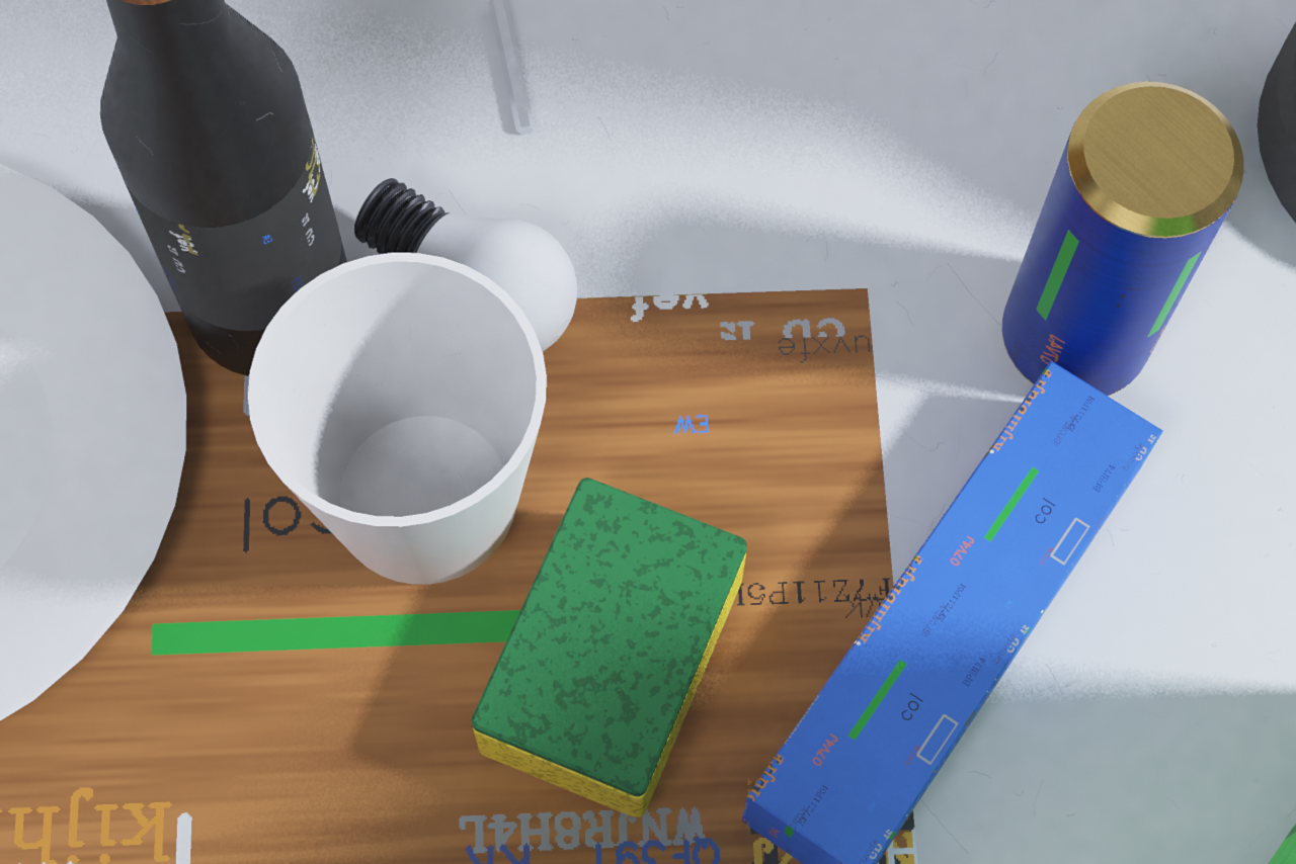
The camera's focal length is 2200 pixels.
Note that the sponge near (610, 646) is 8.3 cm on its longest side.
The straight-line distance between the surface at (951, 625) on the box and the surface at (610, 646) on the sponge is 9.5 cm.
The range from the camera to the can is 56.9 cm.
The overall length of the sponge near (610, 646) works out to 8.3 cm.
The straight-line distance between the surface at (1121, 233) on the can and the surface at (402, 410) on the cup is 22 cm.
